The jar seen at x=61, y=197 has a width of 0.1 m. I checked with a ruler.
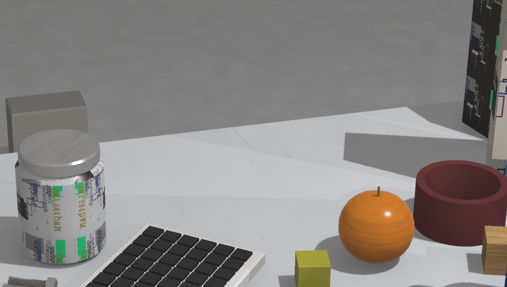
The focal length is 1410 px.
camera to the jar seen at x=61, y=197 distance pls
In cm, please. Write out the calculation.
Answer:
Physical size = 10.0 cm (given)
Endpoints: (17, 199), (105, 195)
Apparent size = √((105 - 17)² + (199 - 195)²) = 88 px
Distance = focal length · physical size / apparent size = 1410 · 10.0 / 88 = 160.2 cm
